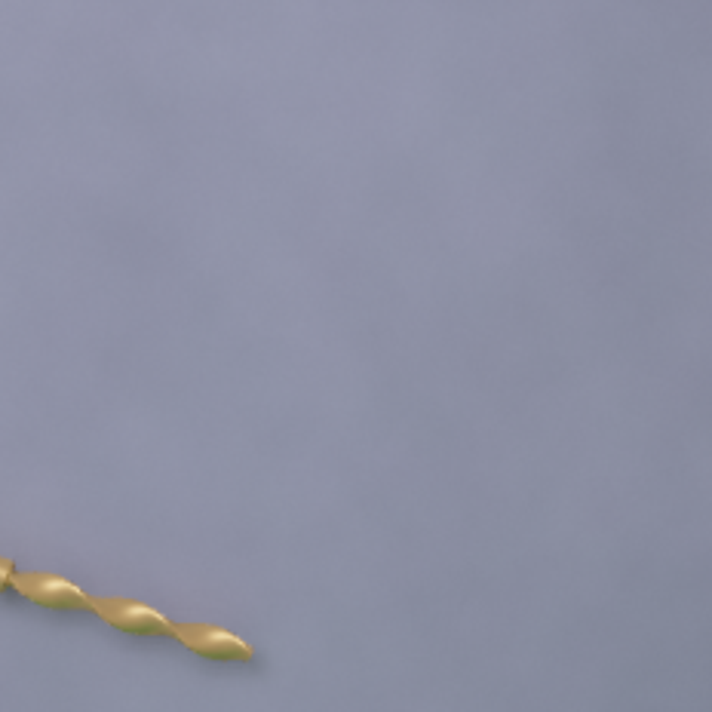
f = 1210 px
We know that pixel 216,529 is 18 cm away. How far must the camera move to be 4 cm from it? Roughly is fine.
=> 14 cm
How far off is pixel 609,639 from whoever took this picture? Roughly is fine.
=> About 19 cm
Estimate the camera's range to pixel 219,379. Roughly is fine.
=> About 18 cm
